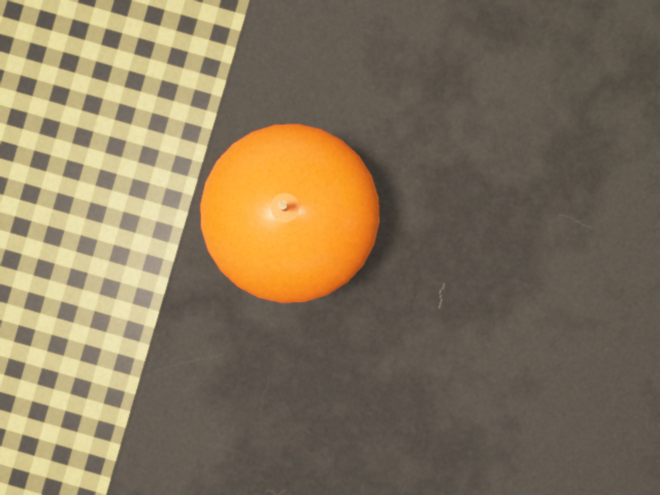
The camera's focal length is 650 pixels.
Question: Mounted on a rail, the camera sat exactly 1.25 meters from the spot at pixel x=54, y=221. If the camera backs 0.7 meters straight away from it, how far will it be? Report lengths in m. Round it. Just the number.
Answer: 1.95

